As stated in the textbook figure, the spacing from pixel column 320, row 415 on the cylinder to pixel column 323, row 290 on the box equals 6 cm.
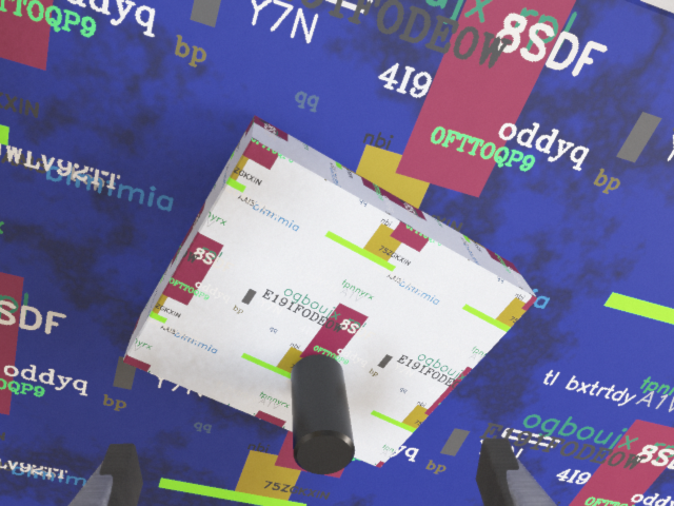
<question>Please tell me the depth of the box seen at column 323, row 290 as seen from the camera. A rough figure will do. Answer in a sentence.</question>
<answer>The camera is 29 cm from the box seen at column 323, row 290.</answer>
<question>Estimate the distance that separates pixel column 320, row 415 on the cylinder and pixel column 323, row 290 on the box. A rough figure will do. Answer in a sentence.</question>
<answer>I'll go with the given 6 cm.</answer>
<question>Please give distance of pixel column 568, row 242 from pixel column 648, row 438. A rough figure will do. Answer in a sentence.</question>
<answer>I get 18 cm.</answer>
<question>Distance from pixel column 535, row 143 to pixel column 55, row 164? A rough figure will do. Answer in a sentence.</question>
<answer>I get 24 cm.</answer>
